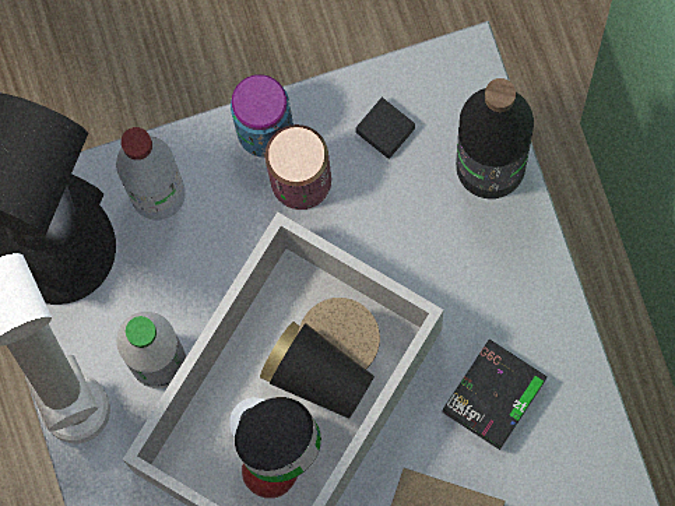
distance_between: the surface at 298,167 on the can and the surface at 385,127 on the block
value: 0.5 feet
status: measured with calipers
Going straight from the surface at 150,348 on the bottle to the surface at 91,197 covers 0.6 feet.
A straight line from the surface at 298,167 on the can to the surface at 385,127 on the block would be 0.5 feet long.
